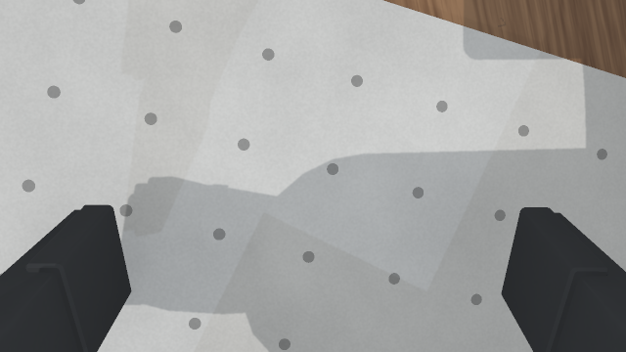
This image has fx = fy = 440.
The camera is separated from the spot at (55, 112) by 0.11 meters.
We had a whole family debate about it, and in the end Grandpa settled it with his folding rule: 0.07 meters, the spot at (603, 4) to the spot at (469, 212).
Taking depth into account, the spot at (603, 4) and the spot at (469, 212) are 0.07 meters apart.
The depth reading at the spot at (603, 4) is 0.12 meters.
